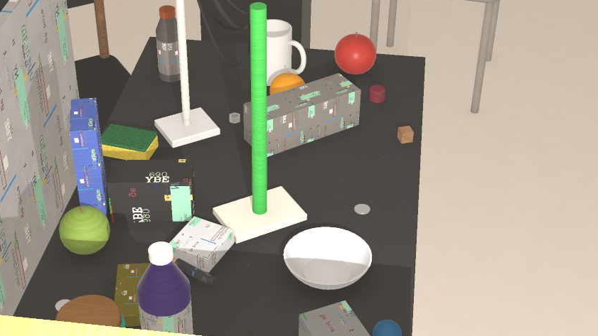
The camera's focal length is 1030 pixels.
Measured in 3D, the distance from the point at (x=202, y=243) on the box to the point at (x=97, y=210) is 0.17 m.
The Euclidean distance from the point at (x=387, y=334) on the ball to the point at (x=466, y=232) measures 1.76 m.
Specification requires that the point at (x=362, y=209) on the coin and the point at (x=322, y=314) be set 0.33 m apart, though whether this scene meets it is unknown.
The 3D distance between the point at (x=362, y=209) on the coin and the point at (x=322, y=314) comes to 0.34 m.
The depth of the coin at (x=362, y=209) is 1.66 m.
